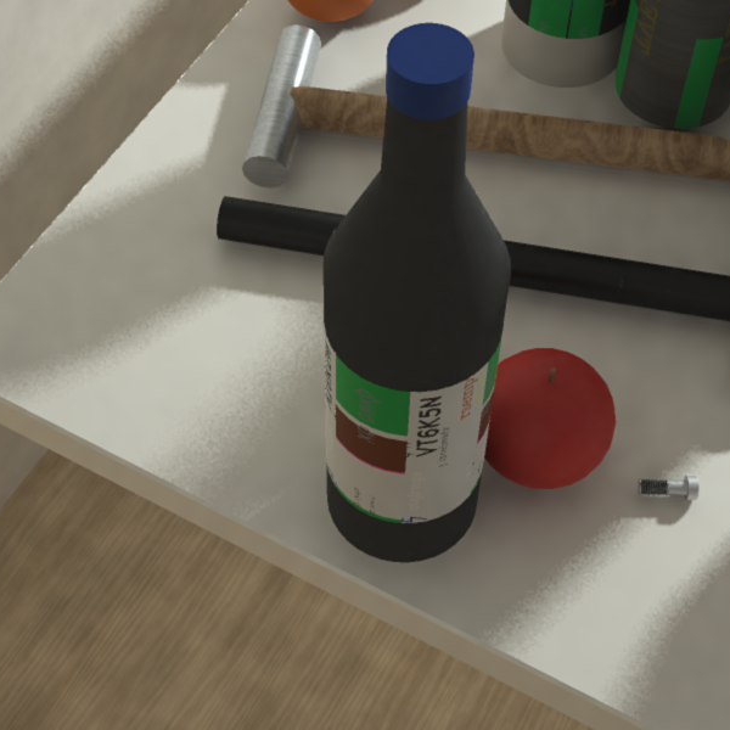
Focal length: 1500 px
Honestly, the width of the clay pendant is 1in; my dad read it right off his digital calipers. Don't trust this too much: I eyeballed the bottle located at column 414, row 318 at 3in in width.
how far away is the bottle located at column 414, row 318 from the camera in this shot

22.9in

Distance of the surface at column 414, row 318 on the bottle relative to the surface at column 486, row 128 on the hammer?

12.7in

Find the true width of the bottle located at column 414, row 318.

2.9in

